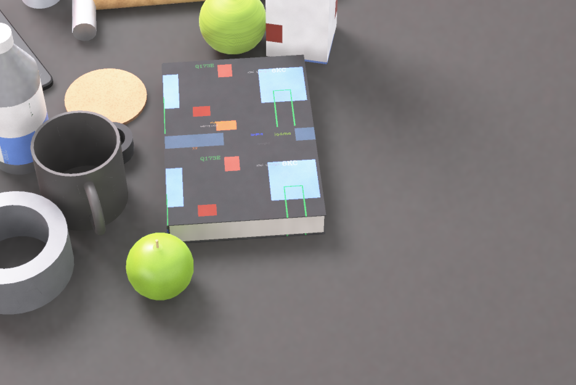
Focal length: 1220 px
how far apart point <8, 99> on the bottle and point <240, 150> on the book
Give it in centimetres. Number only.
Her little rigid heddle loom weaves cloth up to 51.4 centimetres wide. 23.5
